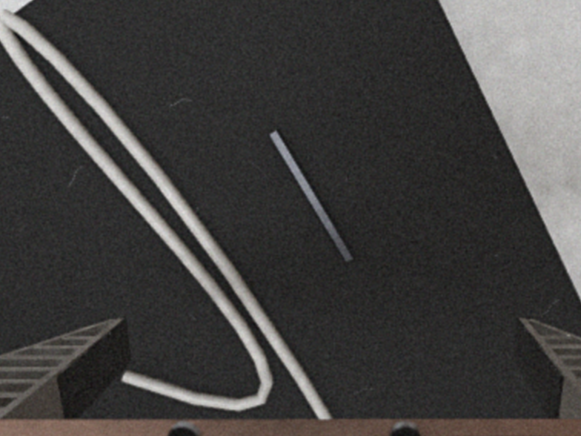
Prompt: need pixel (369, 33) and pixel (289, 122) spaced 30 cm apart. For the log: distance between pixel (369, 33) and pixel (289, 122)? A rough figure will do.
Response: Estimated: 5 cm.

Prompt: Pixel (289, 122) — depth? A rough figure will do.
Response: It's about 21 cm away.

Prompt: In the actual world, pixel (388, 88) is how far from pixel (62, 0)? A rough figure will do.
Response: Straight line: 14 cm.

